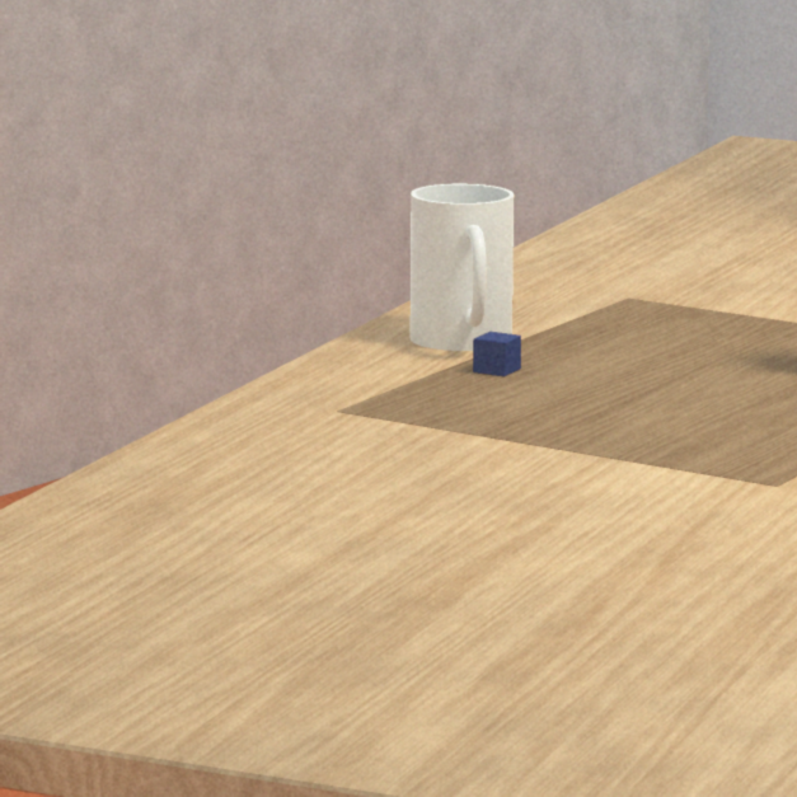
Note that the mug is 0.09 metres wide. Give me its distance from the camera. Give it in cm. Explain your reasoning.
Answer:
Real size ≈ 9.0 cm (as stated)
Edge pixels: (411, 267), (512, 267)
Size in the image = 512 − 411 = 101 px
Focal length ≈ 3490 px
Distance = focal length × real size / size in the image = 3490 × 9.0 / 101 = 311.0 cm
